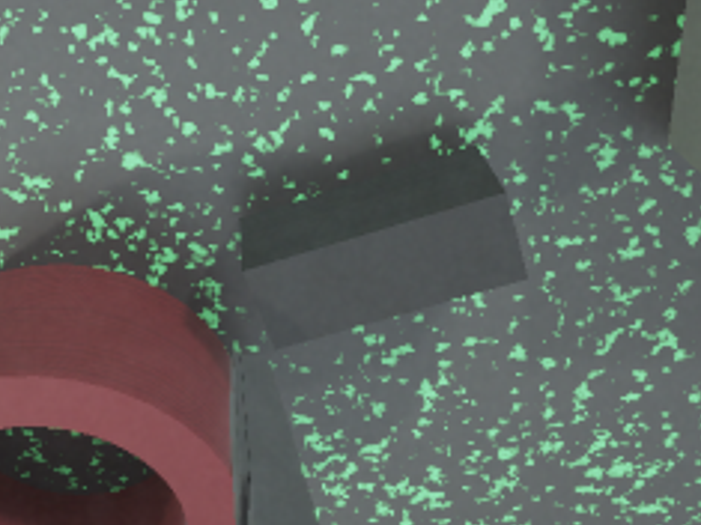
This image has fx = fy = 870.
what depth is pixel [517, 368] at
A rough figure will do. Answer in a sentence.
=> The distance from the camera to pixel [517, 368] is 11 inches.
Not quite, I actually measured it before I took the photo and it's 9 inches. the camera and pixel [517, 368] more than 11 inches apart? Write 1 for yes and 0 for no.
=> 0
